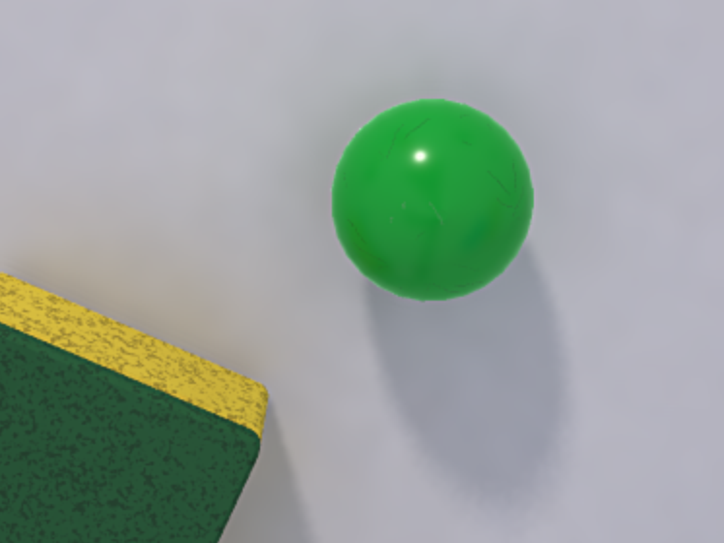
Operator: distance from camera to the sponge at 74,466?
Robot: 9 in
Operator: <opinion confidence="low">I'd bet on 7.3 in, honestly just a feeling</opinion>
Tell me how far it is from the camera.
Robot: 9 in
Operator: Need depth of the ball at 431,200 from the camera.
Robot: 8.6 in
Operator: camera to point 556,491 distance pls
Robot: 10.8 in
